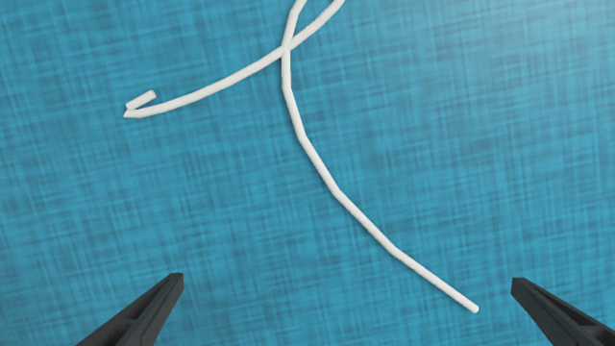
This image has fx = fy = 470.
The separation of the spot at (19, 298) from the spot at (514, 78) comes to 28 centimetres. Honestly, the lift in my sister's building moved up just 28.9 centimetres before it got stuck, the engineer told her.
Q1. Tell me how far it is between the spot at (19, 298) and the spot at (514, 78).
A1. 28 centimetres

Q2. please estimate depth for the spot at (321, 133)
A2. 23.6 centimetres

